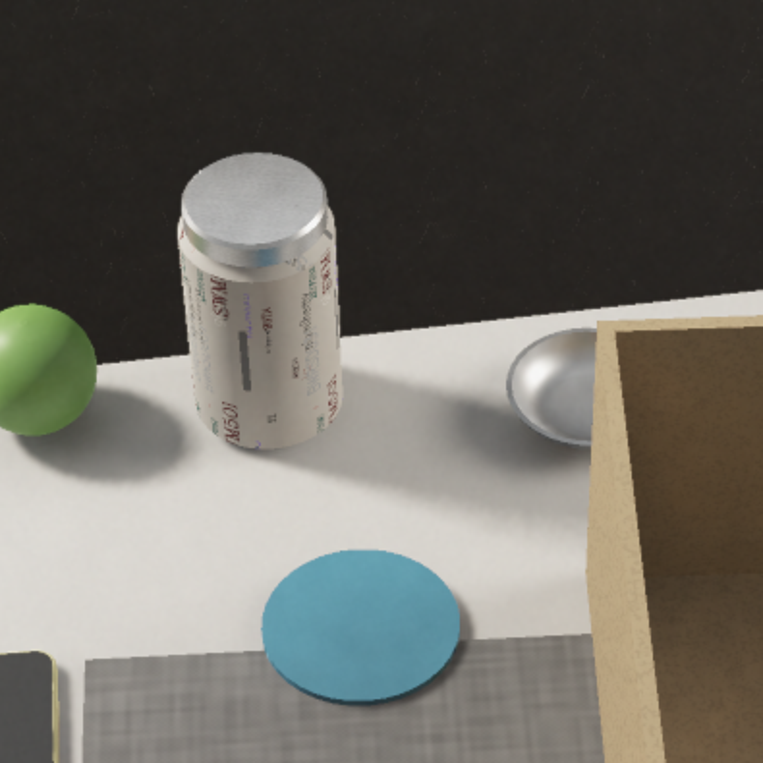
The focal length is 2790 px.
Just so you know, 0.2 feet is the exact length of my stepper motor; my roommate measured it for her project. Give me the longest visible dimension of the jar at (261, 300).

0.5 feet

